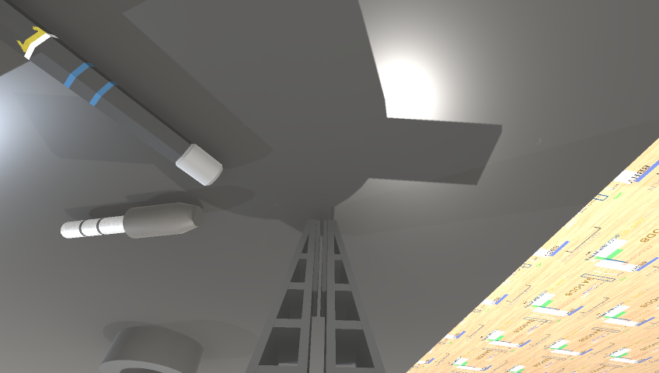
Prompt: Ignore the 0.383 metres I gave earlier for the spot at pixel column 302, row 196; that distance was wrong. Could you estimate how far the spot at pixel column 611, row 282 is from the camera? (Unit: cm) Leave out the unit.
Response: 126.5

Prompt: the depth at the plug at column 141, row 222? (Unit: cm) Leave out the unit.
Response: 10.6

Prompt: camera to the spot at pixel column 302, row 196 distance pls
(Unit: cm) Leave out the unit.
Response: 10.9

